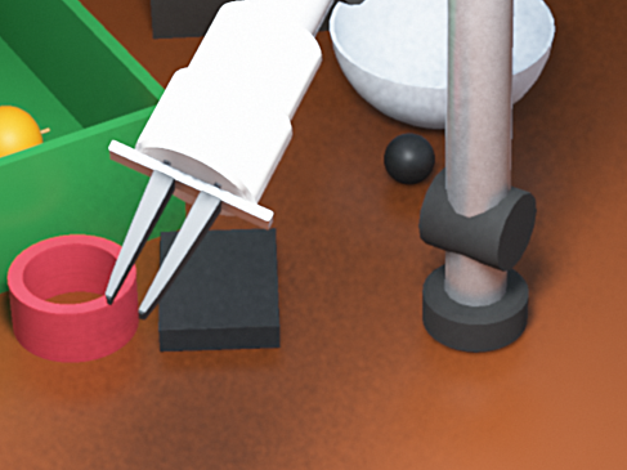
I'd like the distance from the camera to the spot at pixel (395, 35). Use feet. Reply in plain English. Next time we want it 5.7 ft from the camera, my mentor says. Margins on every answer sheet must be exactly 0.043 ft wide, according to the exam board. Seen from the camera, the spot at pixel (395, 35) lies at a depth of 7.8 ft.
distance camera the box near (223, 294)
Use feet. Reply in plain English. In camera coordinates, the box near (223, 294) has a depth of 6.9 ft.
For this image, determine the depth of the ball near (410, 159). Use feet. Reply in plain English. Along the camera's viewing axis, the ball near (410, 159) is 7.3 ft out.
